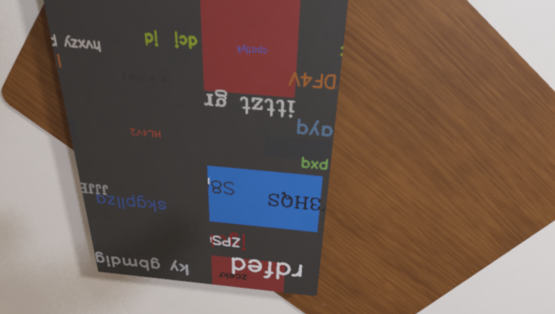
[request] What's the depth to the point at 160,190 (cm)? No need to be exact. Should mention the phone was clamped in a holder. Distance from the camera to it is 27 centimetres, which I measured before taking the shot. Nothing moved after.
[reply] 27 centimetres
